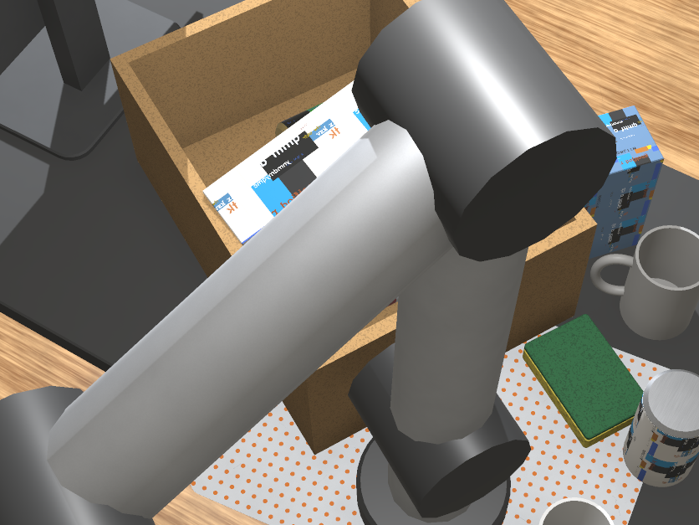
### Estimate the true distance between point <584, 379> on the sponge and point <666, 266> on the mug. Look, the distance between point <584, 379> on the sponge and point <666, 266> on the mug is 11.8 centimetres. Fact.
11.8 centimetres

